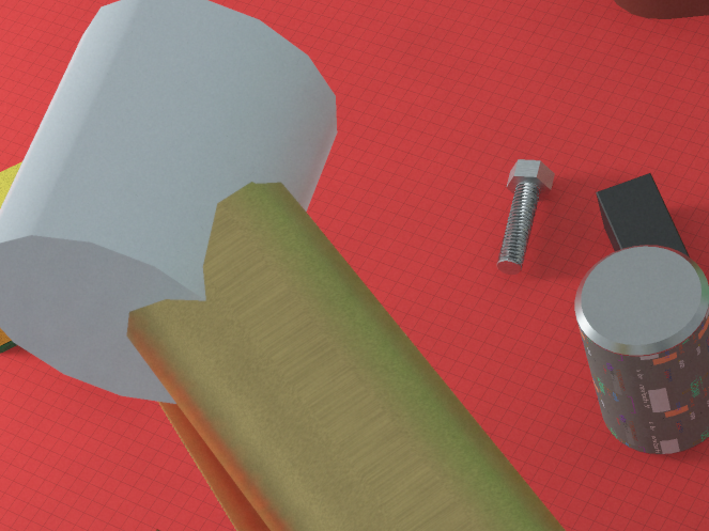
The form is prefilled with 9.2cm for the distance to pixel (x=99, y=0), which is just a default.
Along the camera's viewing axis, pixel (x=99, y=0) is 171cm out.
